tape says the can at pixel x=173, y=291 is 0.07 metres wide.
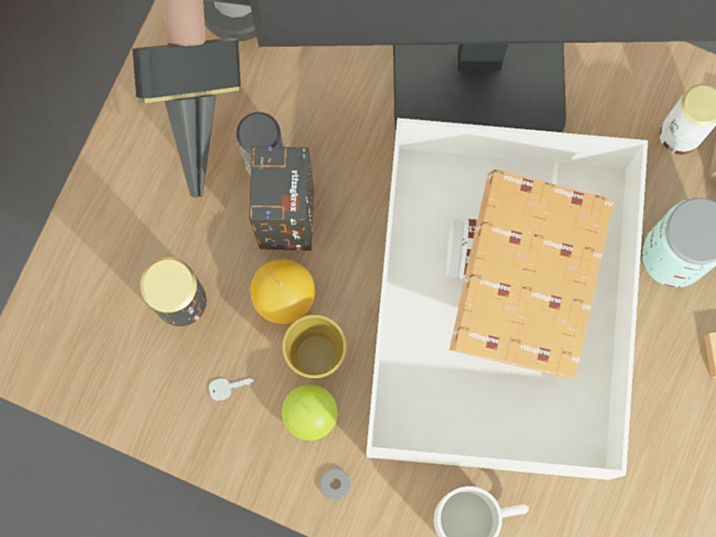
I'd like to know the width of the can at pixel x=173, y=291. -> 0.07 metres
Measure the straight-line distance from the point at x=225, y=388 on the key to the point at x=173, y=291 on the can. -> 0.18 metres
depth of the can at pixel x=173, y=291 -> 1.87 metres
